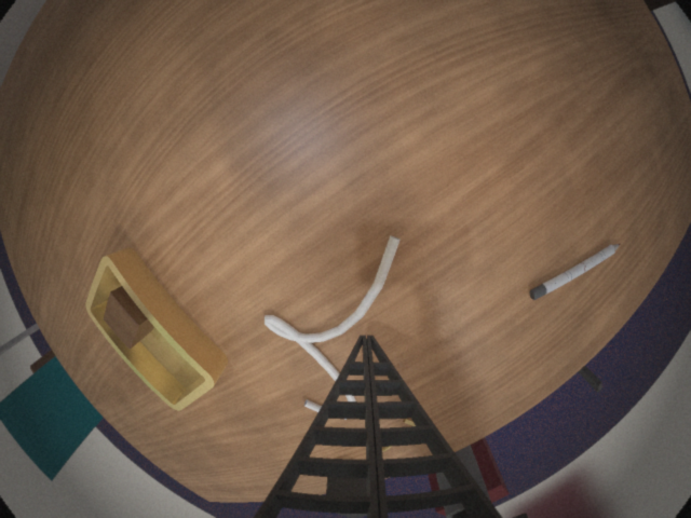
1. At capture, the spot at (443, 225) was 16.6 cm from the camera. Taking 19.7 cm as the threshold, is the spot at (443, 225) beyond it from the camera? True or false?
False
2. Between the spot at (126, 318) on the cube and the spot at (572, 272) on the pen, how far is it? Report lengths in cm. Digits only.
36.8
